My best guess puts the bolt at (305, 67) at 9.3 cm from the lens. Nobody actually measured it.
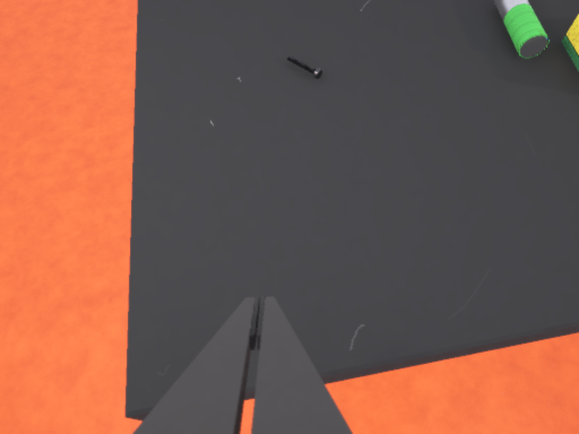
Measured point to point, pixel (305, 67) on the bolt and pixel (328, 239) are 15.1 cm apart.
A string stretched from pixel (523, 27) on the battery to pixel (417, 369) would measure 93.7 cm.
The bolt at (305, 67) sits 31.1 cm from the camera.
